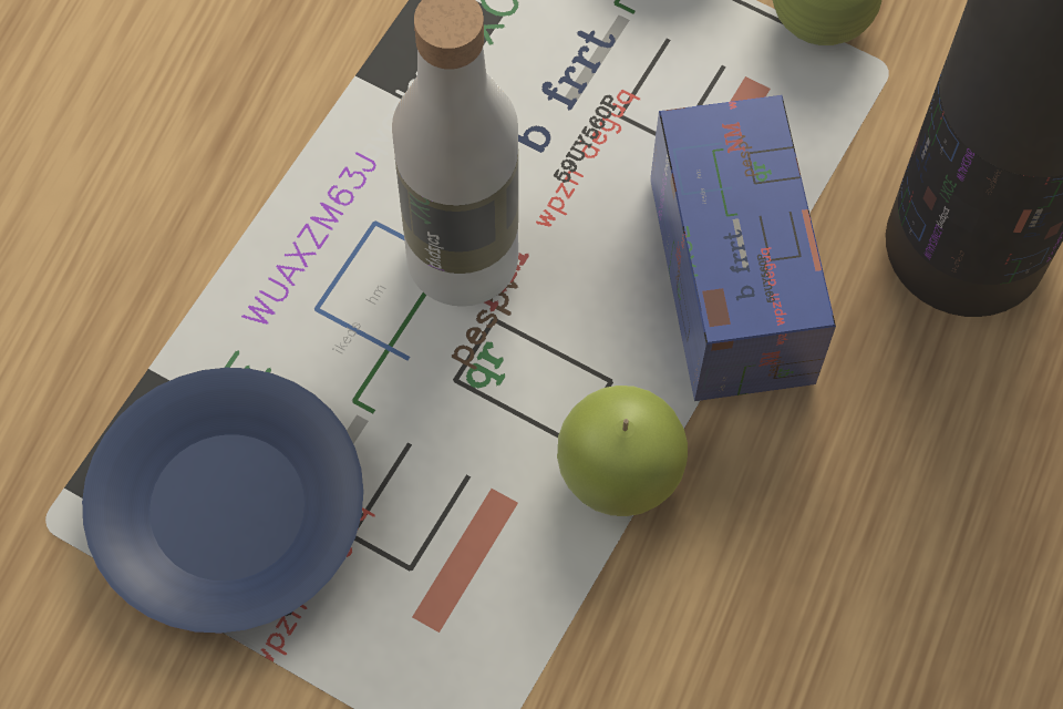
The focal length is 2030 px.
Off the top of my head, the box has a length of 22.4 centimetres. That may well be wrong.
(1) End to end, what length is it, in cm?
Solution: About 15 centimetres
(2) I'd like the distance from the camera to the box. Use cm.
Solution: About 100.7 centimetres
